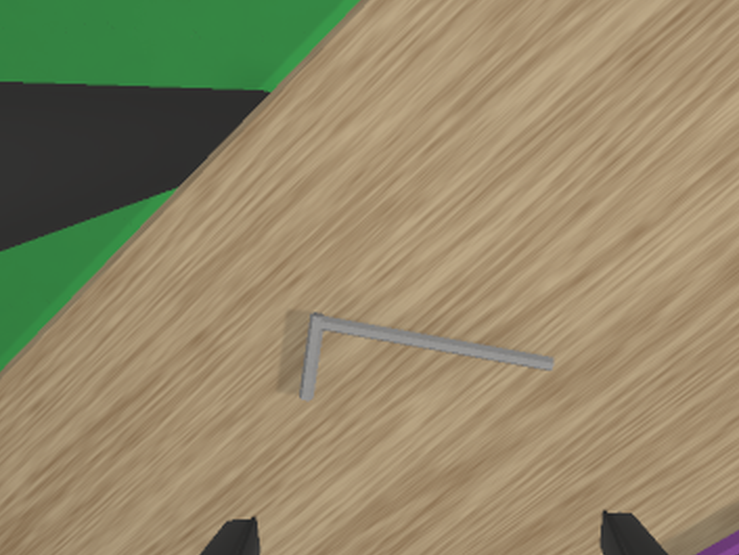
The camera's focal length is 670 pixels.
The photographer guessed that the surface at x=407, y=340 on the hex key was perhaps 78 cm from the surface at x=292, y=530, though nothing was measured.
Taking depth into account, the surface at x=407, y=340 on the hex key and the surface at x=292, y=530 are 7.9 cm apart.
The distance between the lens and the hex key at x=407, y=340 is 19.4 cm.
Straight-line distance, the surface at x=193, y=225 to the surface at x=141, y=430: 6.9 cm.
